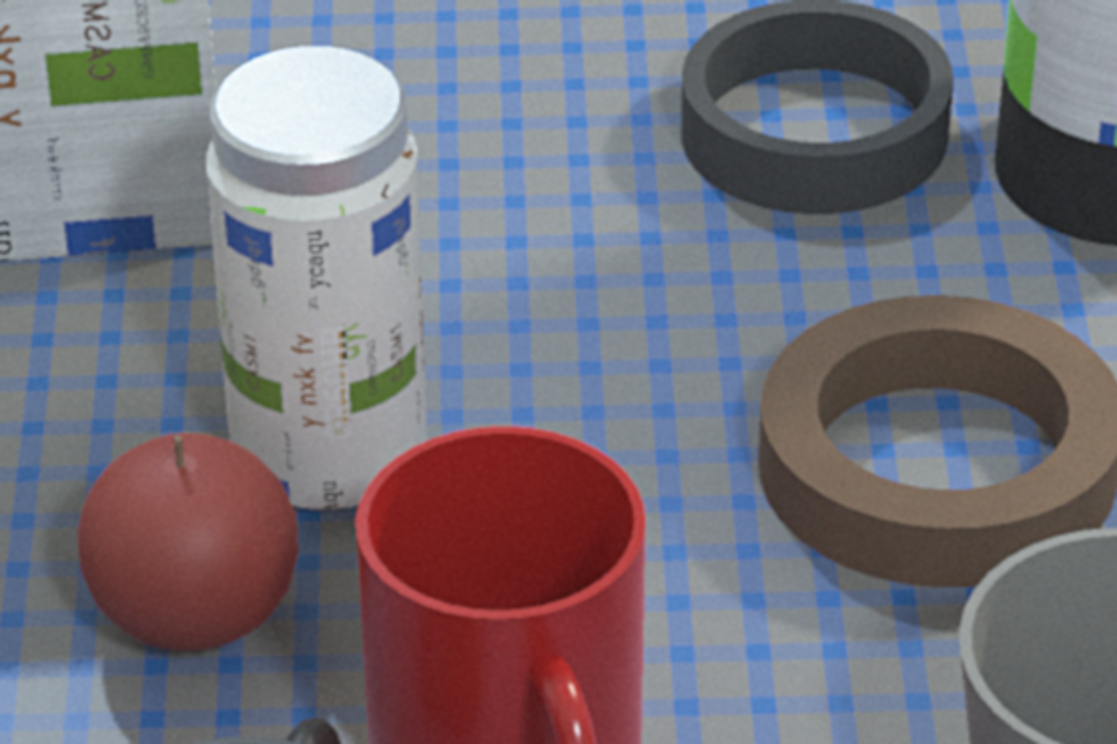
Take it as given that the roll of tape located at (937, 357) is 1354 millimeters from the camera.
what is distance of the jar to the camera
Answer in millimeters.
1251 mm.
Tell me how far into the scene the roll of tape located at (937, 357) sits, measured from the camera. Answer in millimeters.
1354 mm.
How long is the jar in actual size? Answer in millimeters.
162 mm.
